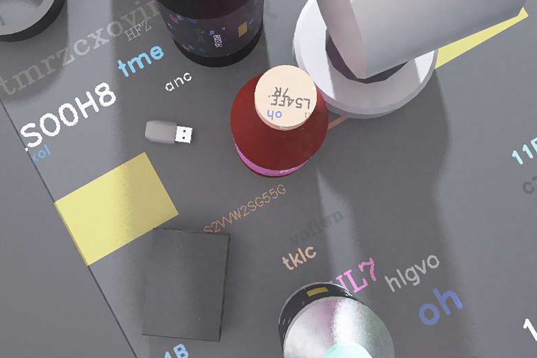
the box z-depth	537 mm
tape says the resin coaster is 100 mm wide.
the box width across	58 mm
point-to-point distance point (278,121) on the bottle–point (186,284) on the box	228 mm
